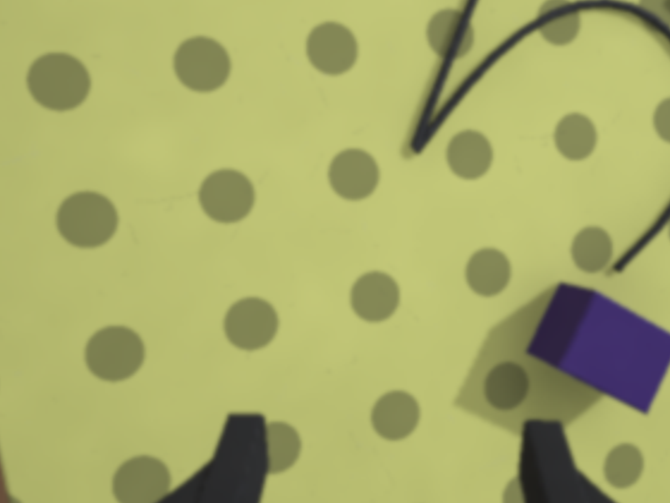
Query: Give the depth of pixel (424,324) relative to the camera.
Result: Around 29.2 cm.
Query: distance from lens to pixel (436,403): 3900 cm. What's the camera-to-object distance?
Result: It looks closer to 29.6 cm, so I'd double-check that 3900 cm.
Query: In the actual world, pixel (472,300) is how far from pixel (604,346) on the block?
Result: Looks like 6 cm.
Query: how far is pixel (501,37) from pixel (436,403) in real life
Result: I get 17.1 cm.
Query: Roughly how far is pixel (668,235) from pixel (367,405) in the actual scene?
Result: Around 17.2 cm, point to point.
